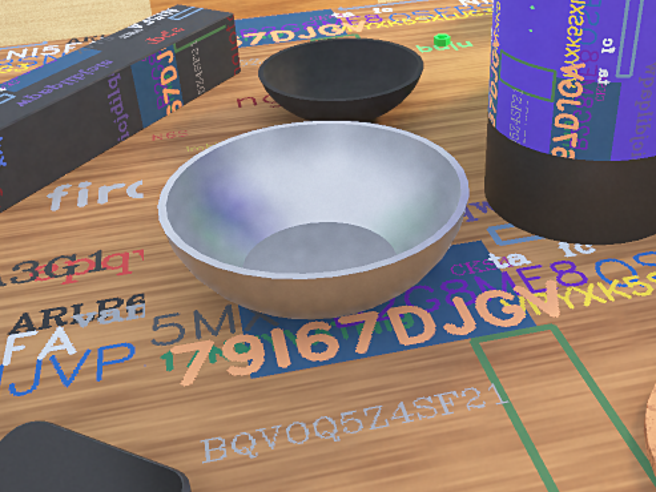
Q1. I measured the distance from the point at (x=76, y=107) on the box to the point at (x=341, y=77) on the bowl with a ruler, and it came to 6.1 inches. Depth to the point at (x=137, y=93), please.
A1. The depth is 17.6 inches.

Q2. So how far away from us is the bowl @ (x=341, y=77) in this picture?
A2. The depth is 19.2 inches.

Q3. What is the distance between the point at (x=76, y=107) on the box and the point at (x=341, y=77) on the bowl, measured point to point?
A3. You said it's 6.1 inches.

